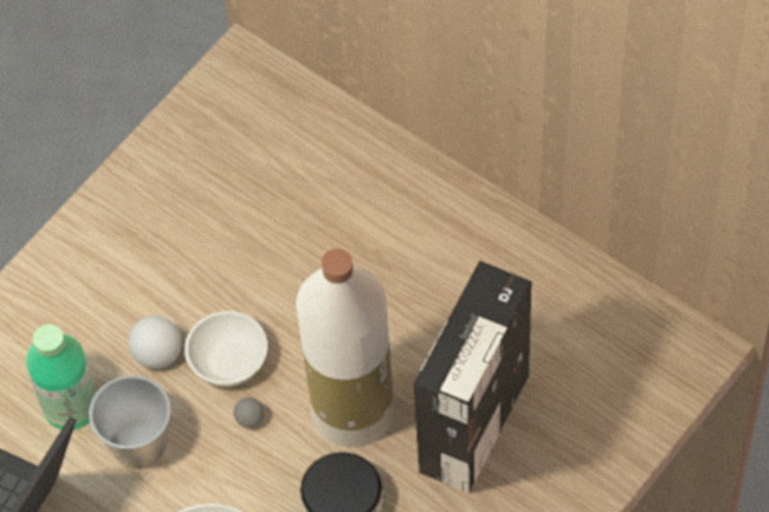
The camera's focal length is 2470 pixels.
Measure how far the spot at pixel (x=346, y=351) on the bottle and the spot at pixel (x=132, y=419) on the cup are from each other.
0.32 m

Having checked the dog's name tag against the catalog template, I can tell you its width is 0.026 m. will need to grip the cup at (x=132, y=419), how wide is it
0.09 m

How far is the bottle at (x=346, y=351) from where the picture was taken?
2.41 m

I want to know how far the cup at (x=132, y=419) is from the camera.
2.63 m

